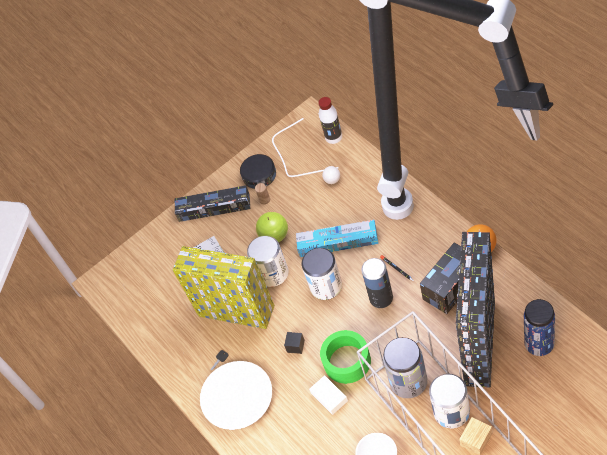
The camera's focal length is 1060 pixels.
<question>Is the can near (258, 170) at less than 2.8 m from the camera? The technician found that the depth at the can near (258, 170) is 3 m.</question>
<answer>no</answer>
